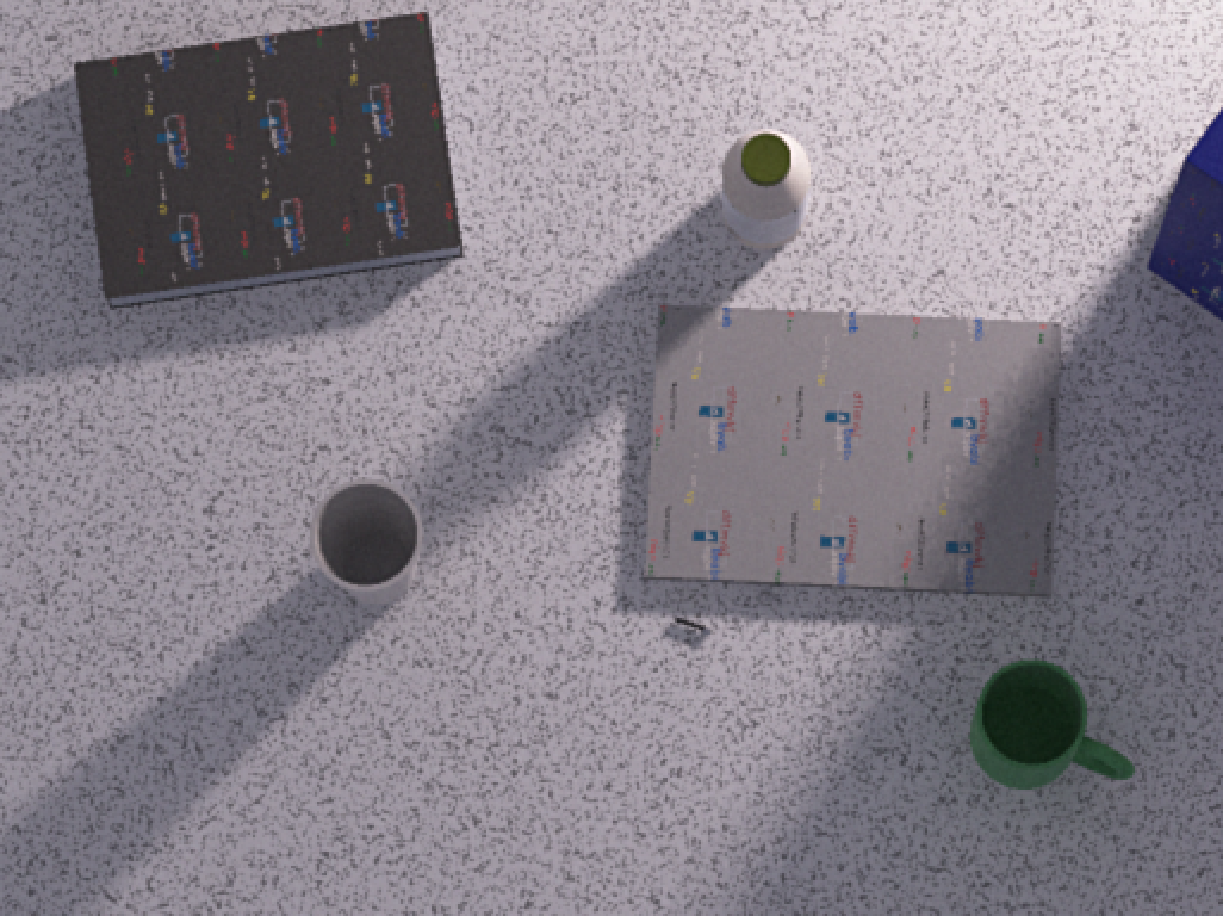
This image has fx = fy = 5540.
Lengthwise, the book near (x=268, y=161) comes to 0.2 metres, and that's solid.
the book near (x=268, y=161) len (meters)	0.2
